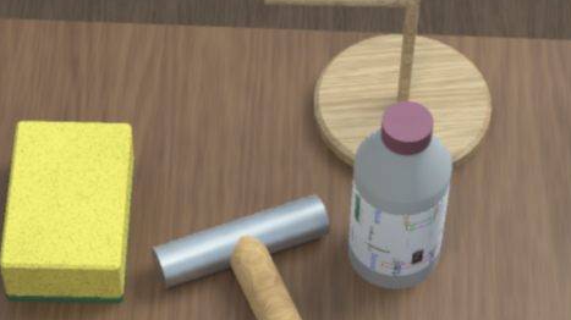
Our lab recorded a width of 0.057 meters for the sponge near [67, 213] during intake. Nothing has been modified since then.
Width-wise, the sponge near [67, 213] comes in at 0.057 meters.
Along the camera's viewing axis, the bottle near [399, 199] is 0.821 meters out.
